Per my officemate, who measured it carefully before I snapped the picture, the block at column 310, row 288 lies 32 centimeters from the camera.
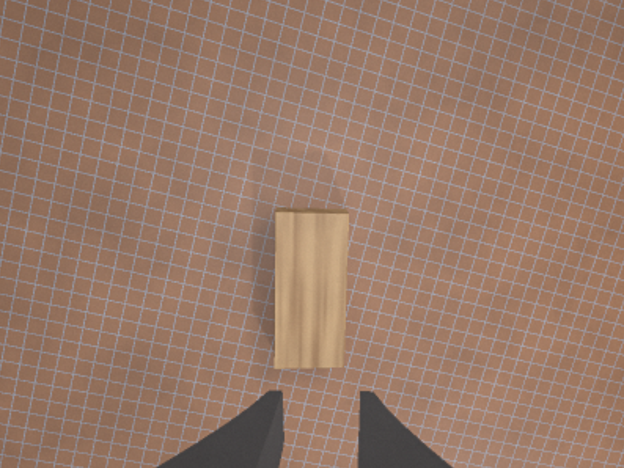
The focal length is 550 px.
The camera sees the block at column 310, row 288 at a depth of 32 centimeters.
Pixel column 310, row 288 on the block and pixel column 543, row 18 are 21.1 centimeters apart.
